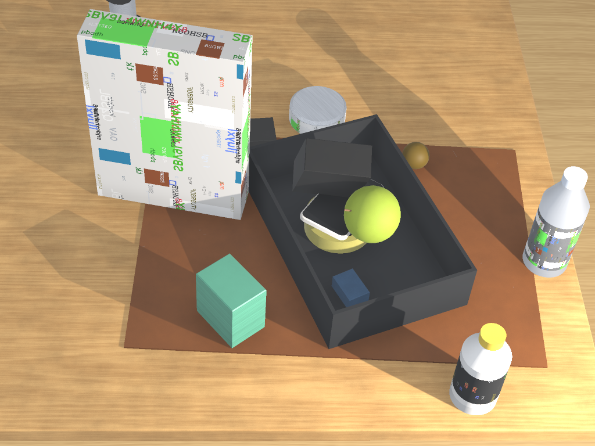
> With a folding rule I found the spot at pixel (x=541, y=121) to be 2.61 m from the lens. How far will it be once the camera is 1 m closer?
1.61 m.
